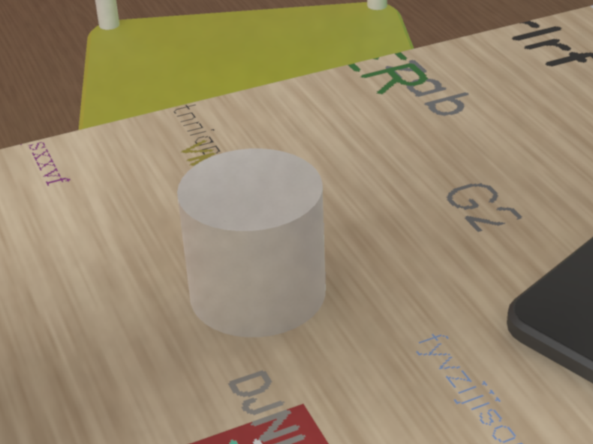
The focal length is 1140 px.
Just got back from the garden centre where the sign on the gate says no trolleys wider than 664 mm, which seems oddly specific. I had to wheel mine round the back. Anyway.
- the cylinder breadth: 43 mm
